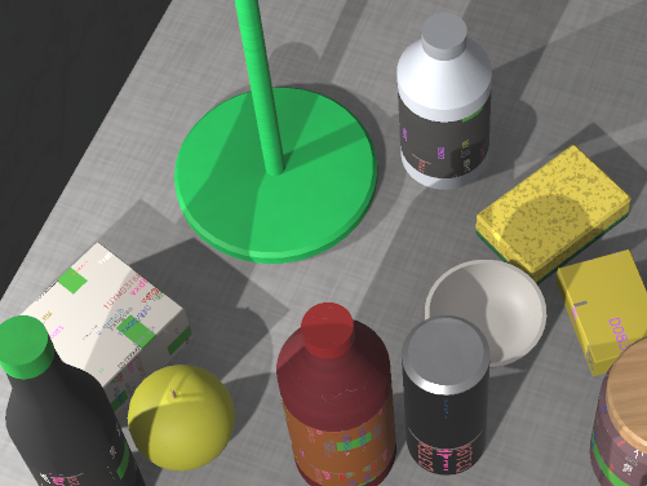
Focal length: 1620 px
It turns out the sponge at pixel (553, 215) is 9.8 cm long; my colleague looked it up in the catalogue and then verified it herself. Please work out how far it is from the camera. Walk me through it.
True size ≈ 9.8 cm (given)
Endpoints: (498, 256), (606, 174)
Apparent size = sqrt((606 - 498)^2 + (256 - 174)^2) = 136 px
Distance from the camera = focal length * true size / apparent size = 1620 * 9.8 / 136 = 116.7 cm
